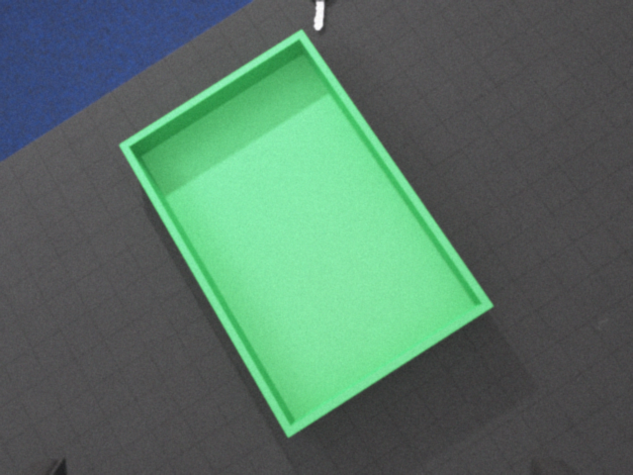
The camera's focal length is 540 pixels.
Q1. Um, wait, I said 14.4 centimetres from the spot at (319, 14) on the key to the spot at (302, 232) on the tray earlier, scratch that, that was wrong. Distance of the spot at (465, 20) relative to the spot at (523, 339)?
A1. 23.1 centimetres

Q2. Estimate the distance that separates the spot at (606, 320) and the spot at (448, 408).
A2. Looks like 11.8 centimetres.

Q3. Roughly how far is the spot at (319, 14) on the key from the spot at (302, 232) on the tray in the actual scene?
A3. That's roughly 16.5 centimetres.

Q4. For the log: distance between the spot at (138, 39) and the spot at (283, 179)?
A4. Roughly 114.2 centimetres in a straight line.

